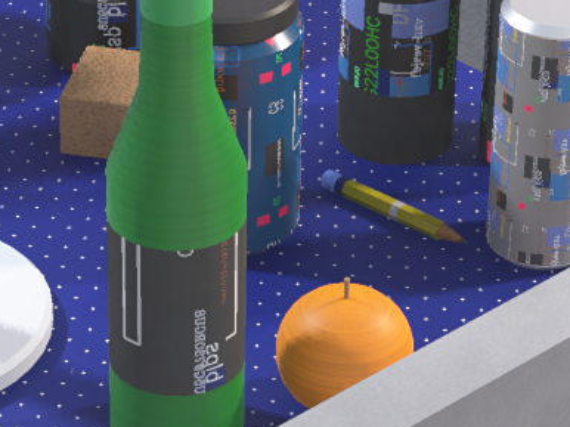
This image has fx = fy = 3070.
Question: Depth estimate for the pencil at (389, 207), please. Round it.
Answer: ~5 feet

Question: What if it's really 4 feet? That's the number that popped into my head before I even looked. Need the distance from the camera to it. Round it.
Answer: ~5 feet

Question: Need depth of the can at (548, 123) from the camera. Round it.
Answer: ~5 feet

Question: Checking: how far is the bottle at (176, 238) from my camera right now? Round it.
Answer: ~4 feet

